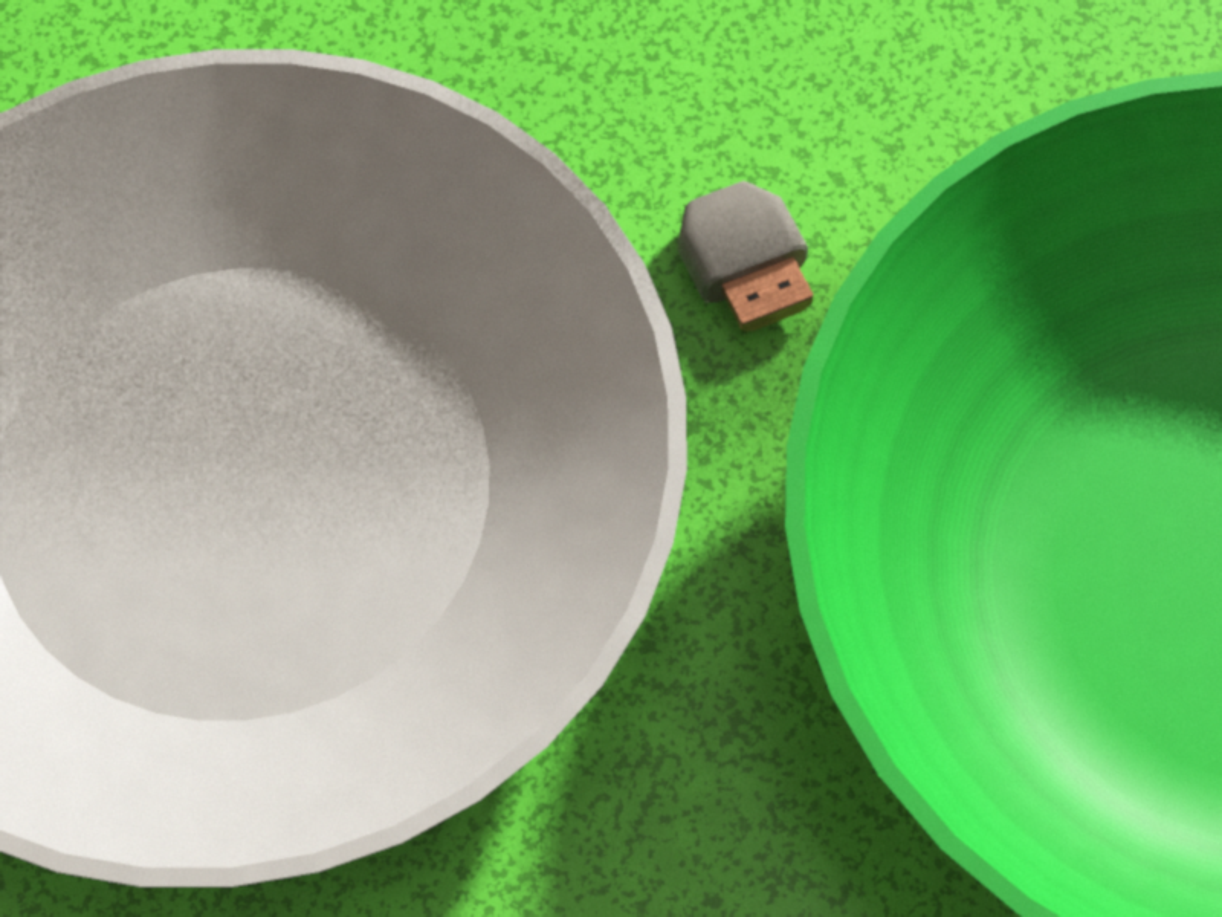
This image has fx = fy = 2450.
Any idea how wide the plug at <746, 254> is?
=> The true width of the plug at <746, 254> is 21 millimeters.
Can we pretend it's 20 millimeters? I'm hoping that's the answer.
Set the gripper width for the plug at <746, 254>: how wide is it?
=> For the plug at <746, 254>, the width is 21 millimeters.
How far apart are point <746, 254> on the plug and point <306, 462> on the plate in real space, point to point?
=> In the real scene, point <746, 254> on the plug and point <306, 462> on the plate are separated by 86 millimeters, point to point.
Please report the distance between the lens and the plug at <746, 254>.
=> The plug at <746, 254> is at a depth of 438 millimeters.
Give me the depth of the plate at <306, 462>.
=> The scene depth at the plate at <306, 462> is 426 millimeters.
